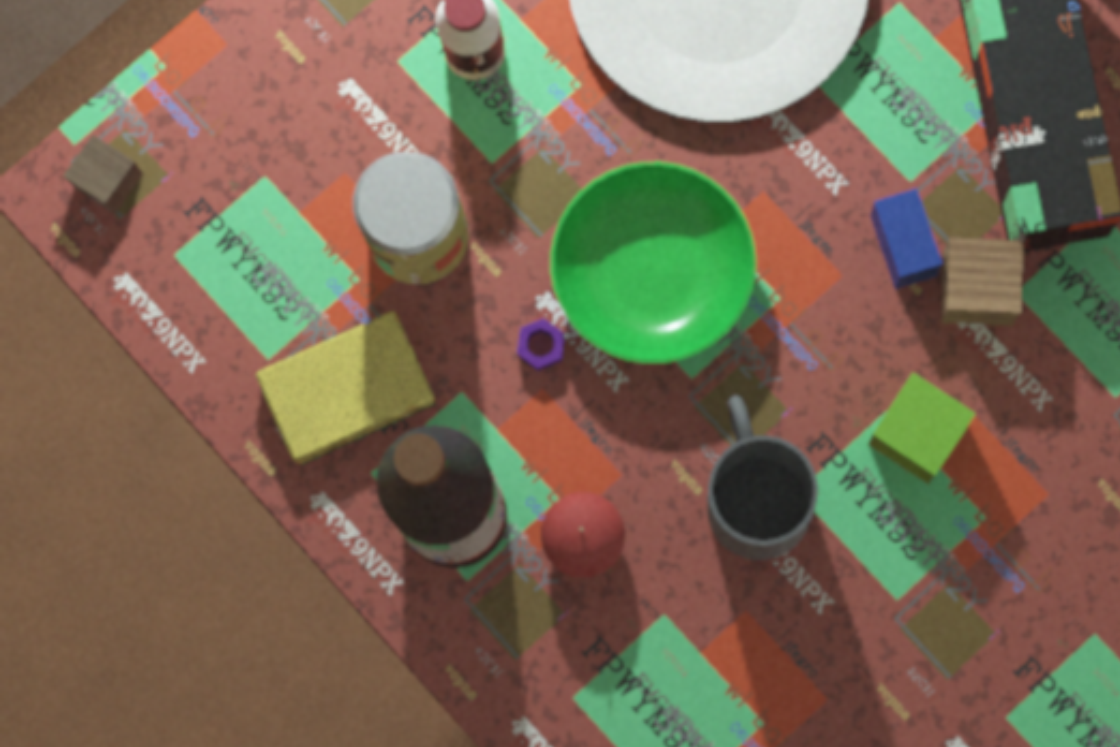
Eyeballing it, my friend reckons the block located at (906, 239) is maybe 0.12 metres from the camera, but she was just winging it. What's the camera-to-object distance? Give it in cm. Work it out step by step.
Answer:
True size: about 6.5 cm
Edge pixels: (891, 195), (920, 281)
Size in pixels = sqrt((920 - 891)^2 + (281 - 195)^2) = 91 px
Focal length: about 2850 px
Distance = focal length * true size / size in pixels = 2850 * 6.5 / 91 = 203.6 cm
